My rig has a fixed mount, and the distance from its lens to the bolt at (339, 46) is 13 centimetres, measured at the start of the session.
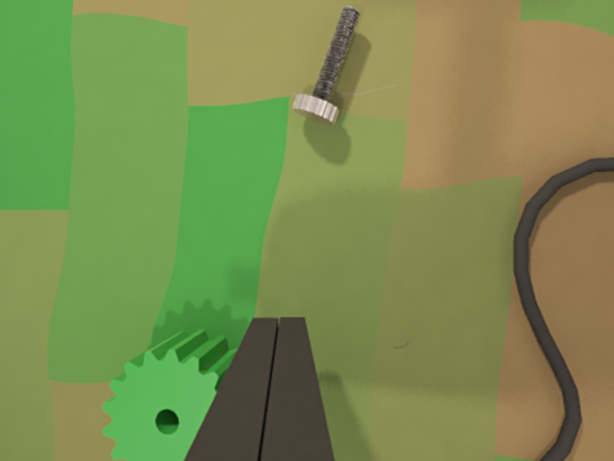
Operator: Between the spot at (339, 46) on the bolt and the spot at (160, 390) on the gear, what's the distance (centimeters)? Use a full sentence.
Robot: Measured in 3D, the distance from the spot at (339, 46) on the bolt to the spot at (160, 390) on the gear is 11.7 cm.
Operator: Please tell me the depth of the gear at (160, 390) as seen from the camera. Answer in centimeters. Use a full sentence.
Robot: Seen from the camera, the gear at (160, 390) lies at a depth of 12.8 cm.
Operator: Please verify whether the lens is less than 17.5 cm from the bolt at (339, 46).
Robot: yes
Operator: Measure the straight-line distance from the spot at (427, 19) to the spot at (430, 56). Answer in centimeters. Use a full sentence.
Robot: Between the spot at (427, 19) and the spot at (430, 56), the distance is 1.2 cm.
